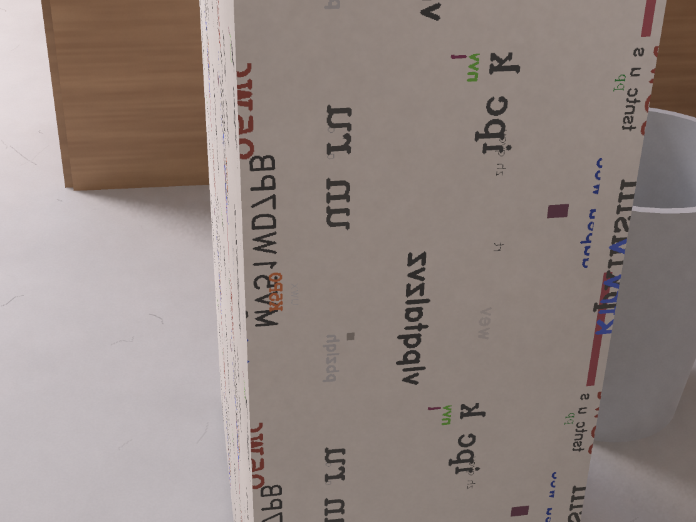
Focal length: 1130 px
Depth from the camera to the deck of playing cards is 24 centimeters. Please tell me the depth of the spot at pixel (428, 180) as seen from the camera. about 17.2 centimeters
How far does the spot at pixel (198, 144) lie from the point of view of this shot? about 51.4 centimeters
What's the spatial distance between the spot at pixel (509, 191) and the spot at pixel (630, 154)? about 2 centimeters
